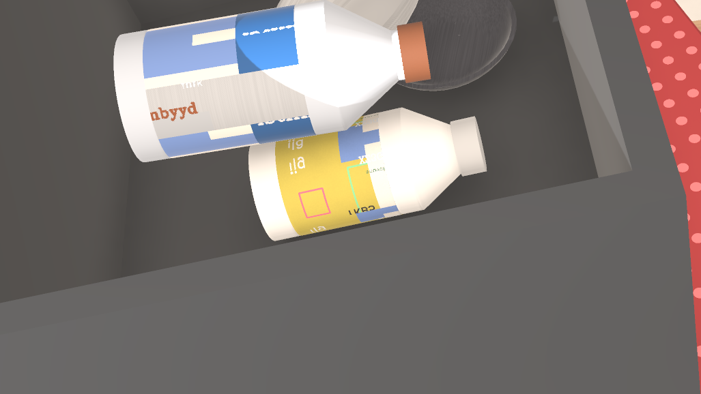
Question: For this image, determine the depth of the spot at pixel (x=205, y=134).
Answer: Around 57.5 cm.

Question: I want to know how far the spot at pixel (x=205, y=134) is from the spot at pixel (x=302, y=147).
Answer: That's roughly 5.5 cm.

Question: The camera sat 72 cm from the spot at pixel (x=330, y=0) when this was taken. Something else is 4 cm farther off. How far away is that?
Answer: That comes to 76 cm.

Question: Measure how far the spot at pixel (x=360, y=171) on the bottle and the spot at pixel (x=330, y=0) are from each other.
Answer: Straight line: 17.4 cm.

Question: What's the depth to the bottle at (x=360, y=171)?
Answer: 58.8 cm.

